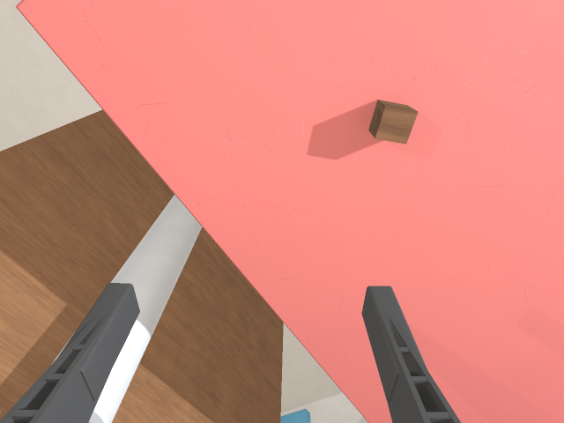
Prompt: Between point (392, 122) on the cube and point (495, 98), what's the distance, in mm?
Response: 69 mm

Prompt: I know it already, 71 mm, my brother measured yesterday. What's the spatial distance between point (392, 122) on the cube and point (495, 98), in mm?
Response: 71 mm

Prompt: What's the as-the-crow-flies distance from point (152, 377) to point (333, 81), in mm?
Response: 613 mm

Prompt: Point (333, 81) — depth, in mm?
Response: 199 mm

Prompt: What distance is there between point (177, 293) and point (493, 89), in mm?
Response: 722 mm

